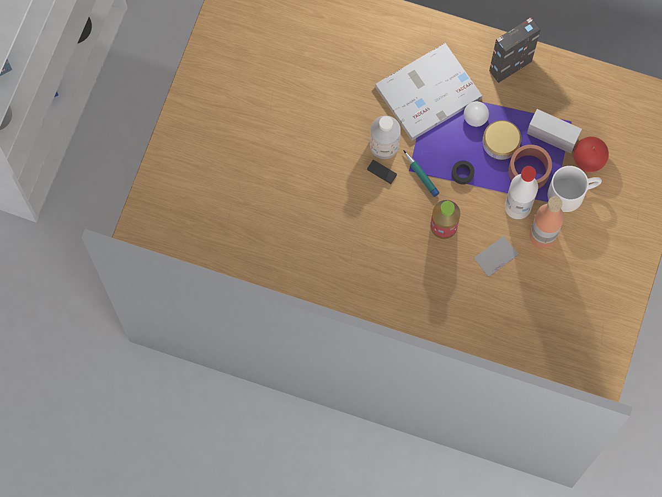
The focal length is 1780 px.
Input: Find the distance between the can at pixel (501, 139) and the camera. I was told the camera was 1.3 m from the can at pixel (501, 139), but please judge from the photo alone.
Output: 3.99 m.
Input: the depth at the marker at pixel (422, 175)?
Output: 3.98 m.
